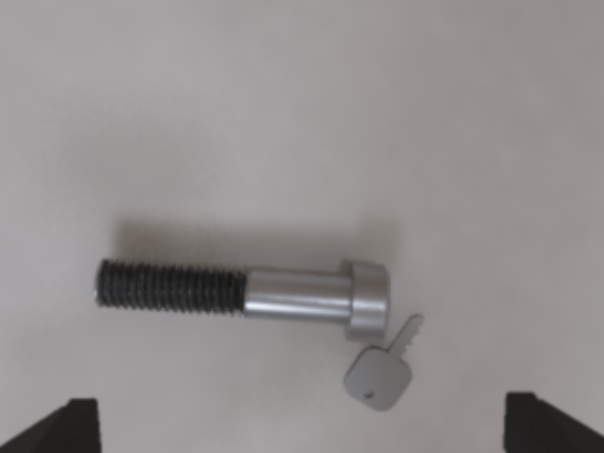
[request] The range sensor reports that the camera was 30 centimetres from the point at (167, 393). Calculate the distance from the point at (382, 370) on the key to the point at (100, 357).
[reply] 12.8 centimetres
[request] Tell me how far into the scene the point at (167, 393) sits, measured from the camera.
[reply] 30 centimetres
